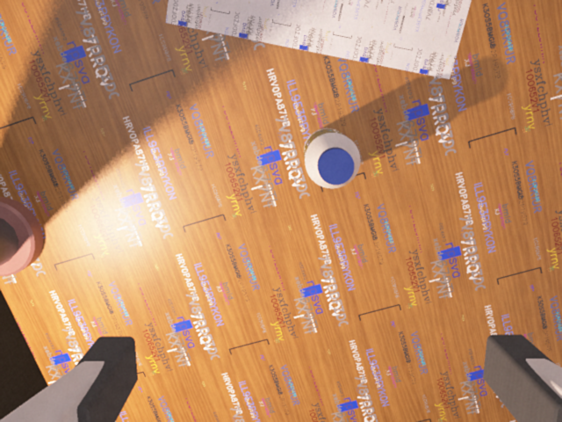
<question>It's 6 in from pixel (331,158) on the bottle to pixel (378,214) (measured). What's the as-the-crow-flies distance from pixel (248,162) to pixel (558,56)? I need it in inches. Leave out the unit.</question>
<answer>13</answer>
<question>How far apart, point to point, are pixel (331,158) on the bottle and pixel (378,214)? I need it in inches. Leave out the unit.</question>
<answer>6</answer>
